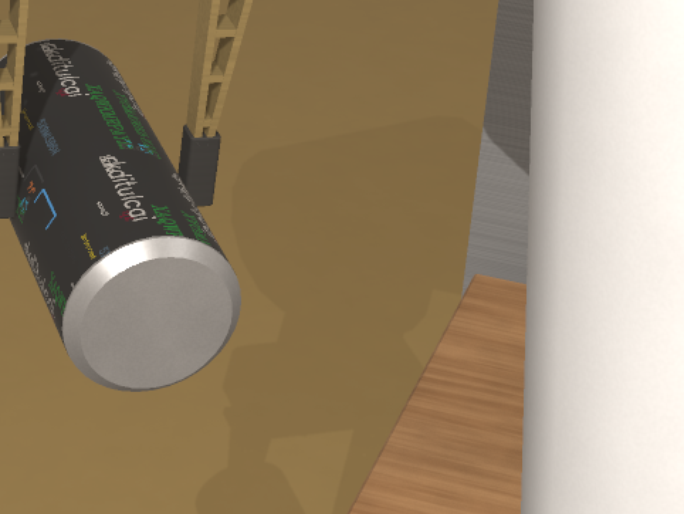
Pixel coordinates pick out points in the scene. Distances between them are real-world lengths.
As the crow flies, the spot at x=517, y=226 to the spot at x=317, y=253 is 1.44 meters.
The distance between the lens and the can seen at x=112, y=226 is 0.56 meters.
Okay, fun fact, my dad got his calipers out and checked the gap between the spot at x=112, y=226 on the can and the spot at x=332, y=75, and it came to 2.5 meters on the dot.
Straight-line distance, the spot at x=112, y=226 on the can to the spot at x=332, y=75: 2.5 meters.
